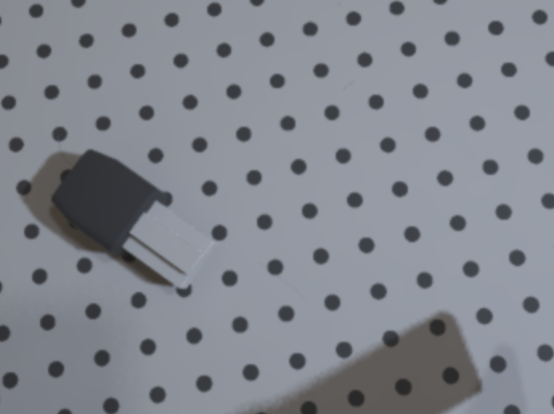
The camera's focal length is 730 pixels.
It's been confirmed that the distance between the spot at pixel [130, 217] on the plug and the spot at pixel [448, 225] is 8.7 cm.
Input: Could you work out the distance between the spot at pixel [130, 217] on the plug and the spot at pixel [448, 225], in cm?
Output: 8.7 cm
